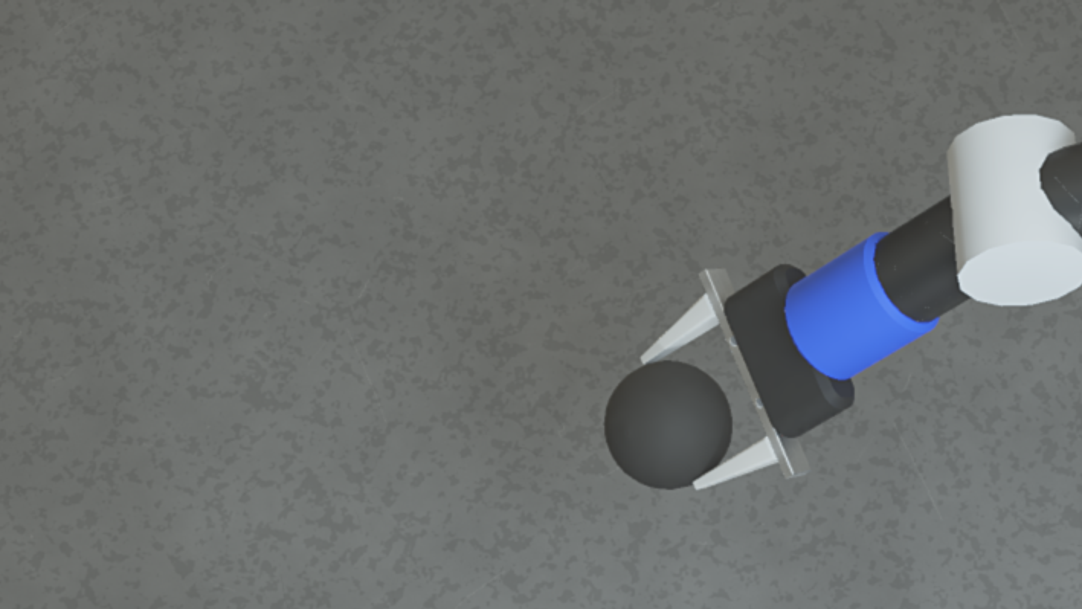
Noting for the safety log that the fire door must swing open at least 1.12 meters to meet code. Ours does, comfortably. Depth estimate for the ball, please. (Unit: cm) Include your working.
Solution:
Actual span ≈ 6.4 cm
Endpoints: (605, 425), (731, 425)
Span in the image = 731 − 605 = 126 px
Focal length ≈ 2660 px
Distance from the camera = focal length × actual span / span in the image = 2660 × 6.4 / 126 = 135.1 cm
